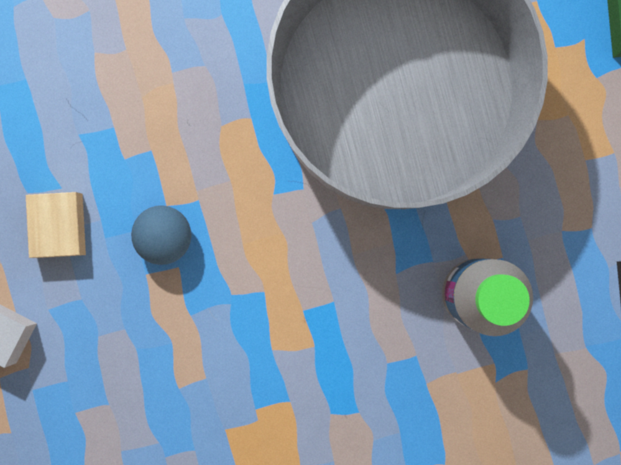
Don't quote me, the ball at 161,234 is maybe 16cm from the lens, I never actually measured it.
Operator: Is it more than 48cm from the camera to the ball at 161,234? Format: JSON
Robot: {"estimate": true}
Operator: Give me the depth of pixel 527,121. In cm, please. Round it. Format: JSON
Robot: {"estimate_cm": 69}
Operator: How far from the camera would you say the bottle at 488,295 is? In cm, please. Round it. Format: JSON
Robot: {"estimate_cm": 66}
